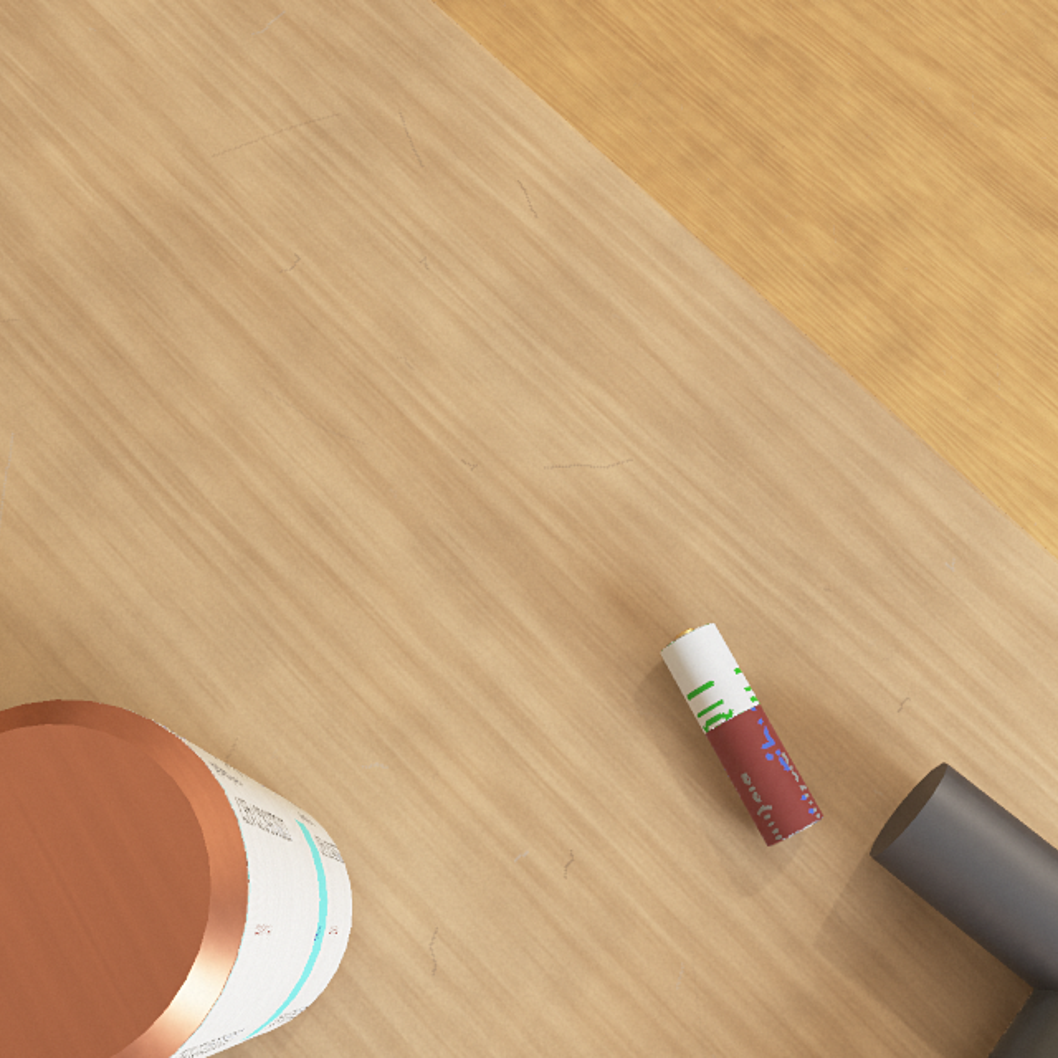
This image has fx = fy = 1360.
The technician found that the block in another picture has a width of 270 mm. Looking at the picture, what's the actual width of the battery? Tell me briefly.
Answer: Around 14 mm, I'd say.
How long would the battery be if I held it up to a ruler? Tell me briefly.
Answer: I'd put the battery at 50 mm.
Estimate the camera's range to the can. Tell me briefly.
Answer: The can sits about 177 mm away.
